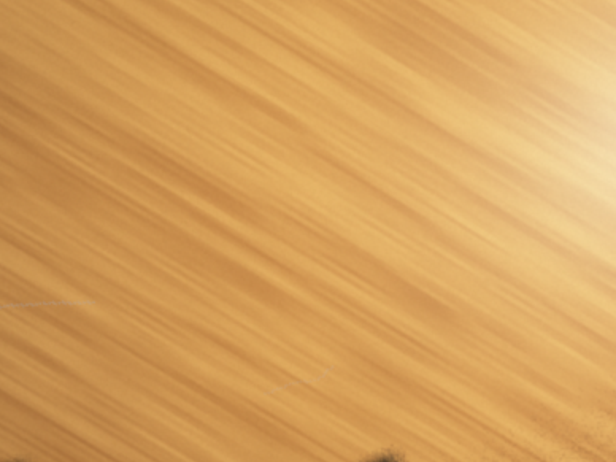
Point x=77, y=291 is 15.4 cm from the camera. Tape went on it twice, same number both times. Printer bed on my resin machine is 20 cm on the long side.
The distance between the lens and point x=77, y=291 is 15.4 cm.
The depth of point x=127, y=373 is 15.4 cm.
